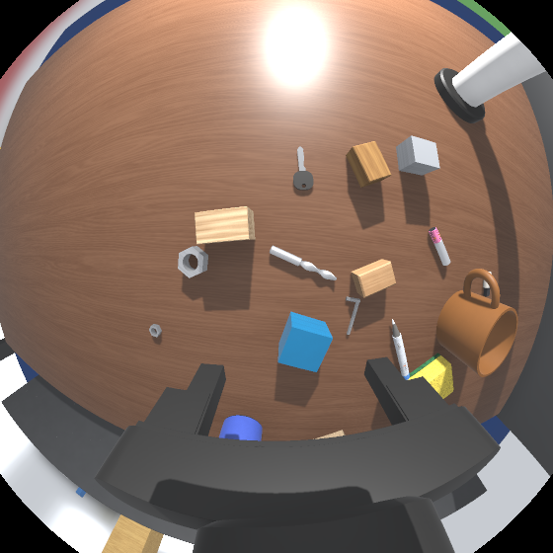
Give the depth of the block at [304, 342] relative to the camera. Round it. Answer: ~17 cm.
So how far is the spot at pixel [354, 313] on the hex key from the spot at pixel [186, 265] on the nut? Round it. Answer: ~17 cm.
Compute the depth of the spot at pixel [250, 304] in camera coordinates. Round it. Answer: ~20 cm.
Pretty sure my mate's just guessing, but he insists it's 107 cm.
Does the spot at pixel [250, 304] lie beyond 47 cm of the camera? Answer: Nope.
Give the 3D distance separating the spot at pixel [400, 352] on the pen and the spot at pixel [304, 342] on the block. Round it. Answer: ~12 cm.
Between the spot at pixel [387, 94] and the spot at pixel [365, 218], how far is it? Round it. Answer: ~16 cm.
